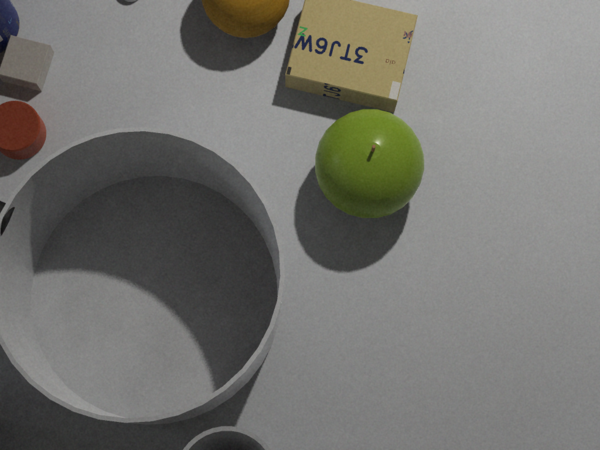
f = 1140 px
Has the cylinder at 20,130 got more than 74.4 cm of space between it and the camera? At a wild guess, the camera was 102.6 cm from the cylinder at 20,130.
Yes
